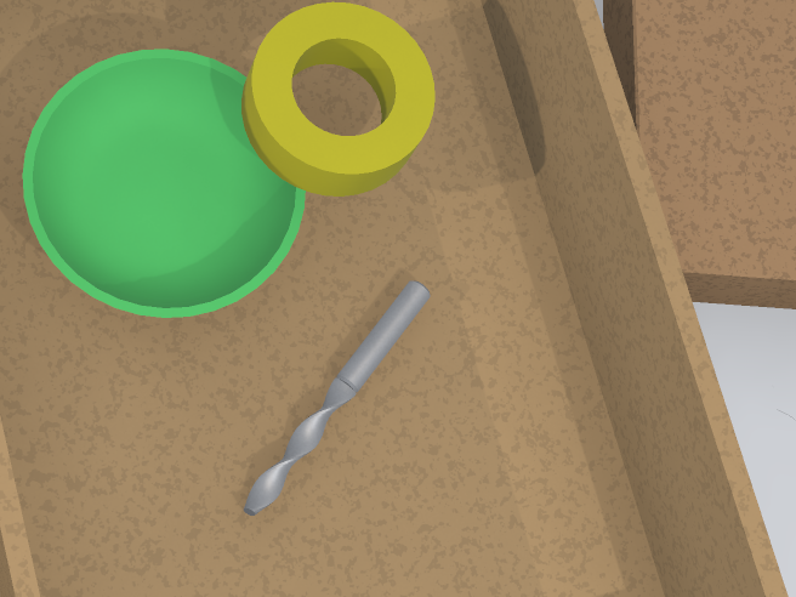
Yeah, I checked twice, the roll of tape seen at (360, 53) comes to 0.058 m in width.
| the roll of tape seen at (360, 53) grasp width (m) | 0.058 |
